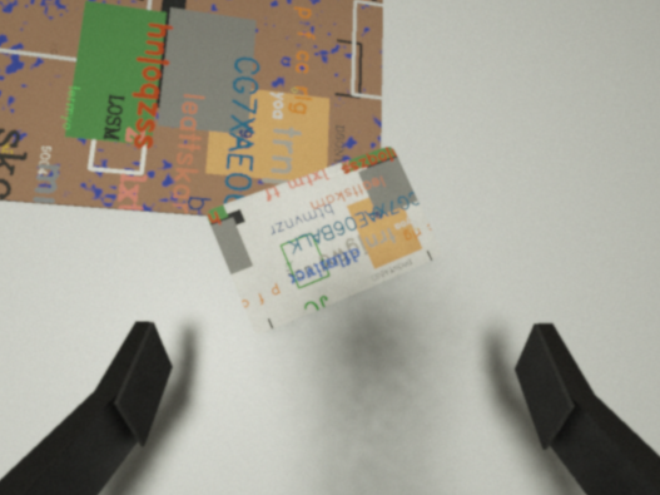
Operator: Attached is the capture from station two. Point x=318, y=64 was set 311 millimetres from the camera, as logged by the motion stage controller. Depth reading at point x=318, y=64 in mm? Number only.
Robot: 311
